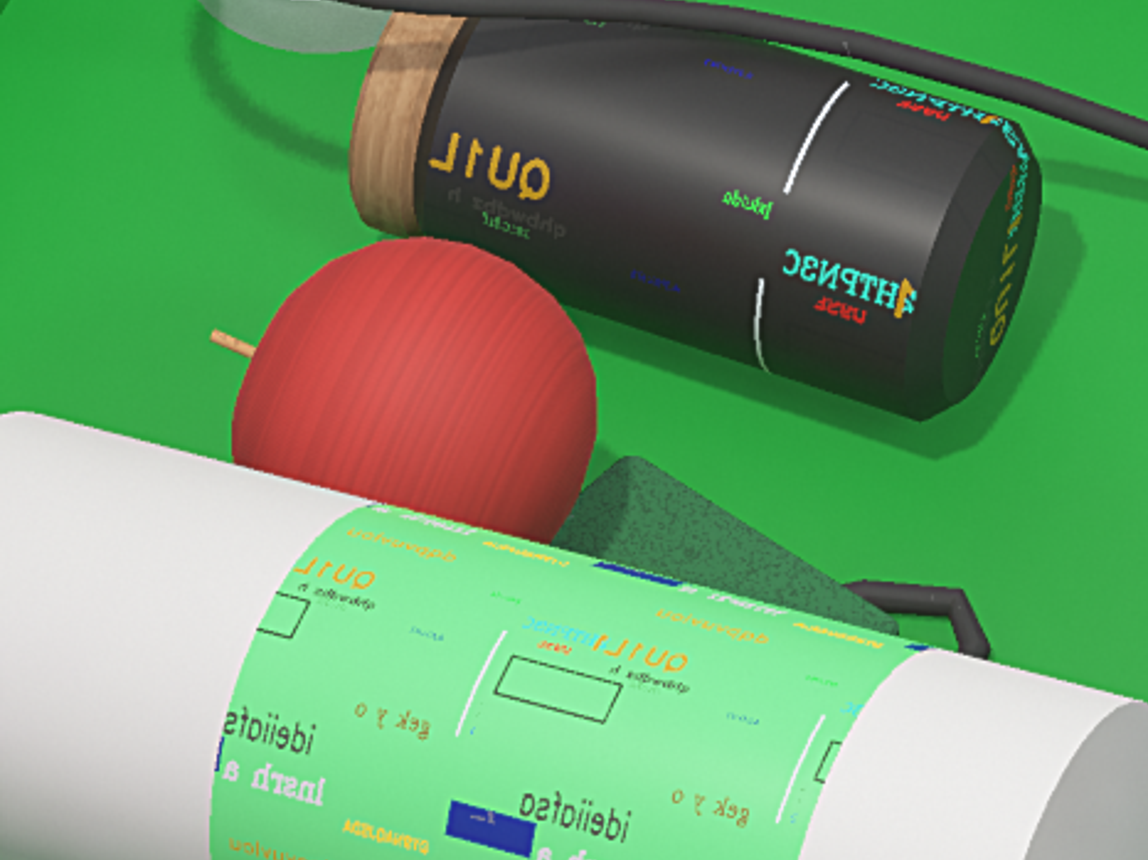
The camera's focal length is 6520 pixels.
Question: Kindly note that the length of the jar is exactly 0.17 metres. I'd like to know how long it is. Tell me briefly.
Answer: It's 0.17 metres long.

